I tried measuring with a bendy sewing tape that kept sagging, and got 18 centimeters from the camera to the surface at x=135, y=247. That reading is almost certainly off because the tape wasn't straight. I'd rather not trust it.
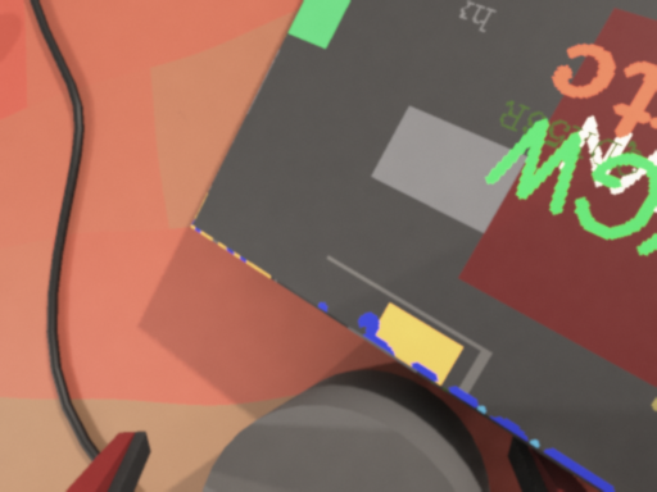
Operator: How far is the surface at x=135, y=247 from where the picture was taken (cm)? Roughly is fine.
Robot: ~15 centimeters
